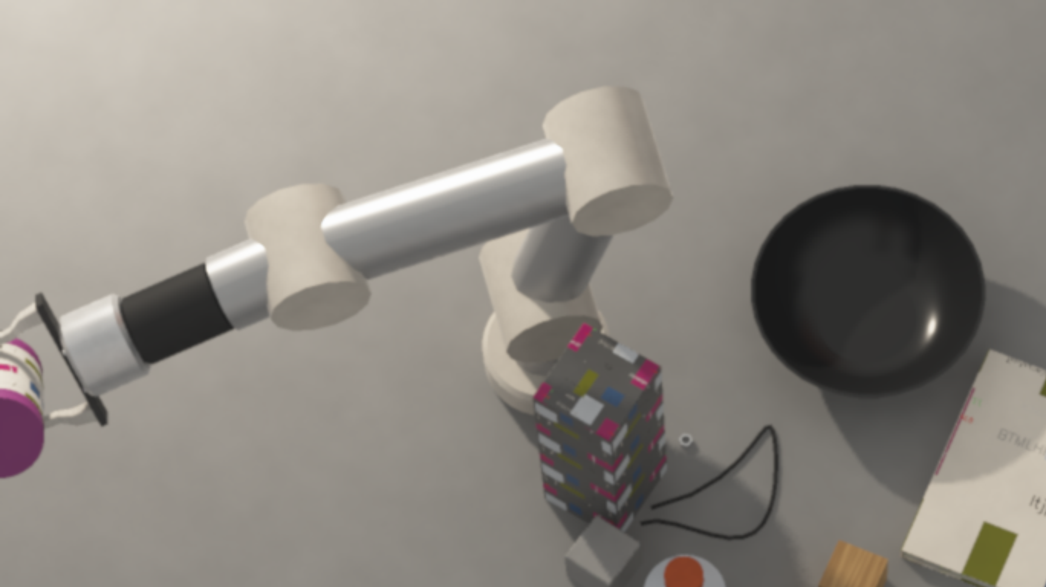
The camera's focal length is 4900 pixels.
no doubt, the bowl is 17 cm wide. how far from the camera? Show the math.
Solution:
True span ≈ 17.0 cm (from the question)
Opposite edges: (751, 291), (984, 291)
Apparent span = 984 - 751 = 233 px
Depth = focal length · true span / apparent span = 4900 · 17.0 / 233 = 357.5 cm
